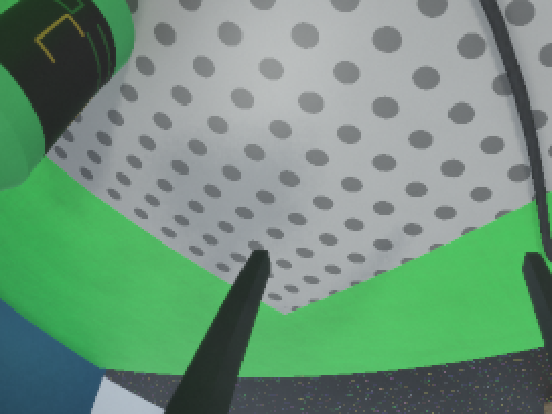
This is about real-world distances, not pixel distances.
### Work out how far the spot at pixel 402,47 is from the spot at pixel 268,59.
5.3cm.

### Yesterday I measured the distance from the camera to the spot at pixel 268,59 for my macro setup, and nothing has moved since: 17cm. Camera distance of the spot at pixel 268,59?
17cm.

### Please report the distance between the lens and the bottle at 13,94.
12.5cm.

